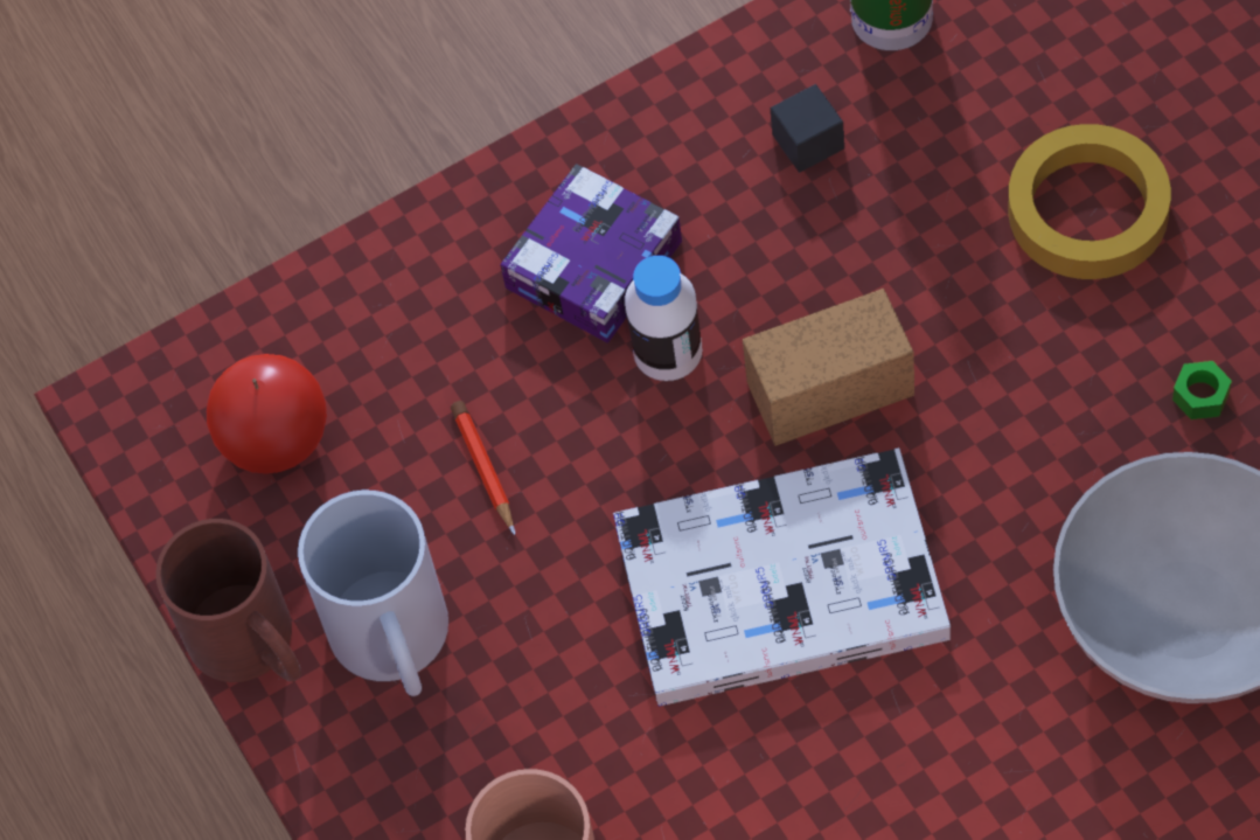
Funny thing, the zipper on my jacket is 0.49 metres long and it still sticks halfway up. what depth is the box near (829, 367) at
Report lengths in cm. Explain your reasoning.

Physical size ≈ 7.5 cm
Opposite edges: (811, 314), (849, 418)
Size in the image = √((849 − 811)² + (418 − 314)²) = 111 px
Focal length ≈ 3460 px
Depth = focal length × physical size ÷ size in the image = 3460 × 7.5 ÷ 111 = 233.8 cm
